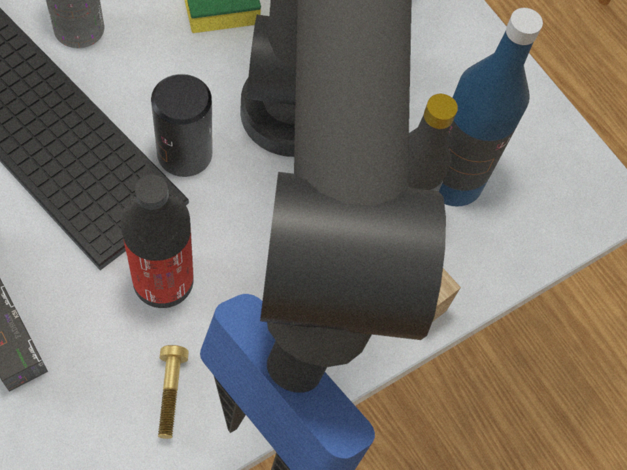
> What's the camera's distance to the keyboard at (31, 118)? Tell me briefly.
110 cm.
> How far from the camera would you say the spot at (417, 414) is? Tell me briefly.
Estimated at 179.7 cm.
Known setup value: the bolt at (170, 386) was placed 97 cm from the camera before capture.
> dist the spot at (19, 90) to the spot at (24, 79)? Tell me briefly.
Straight line: 1.6 cm.
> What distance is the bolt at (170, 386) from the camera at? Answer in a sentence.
You said it's 97 cm.
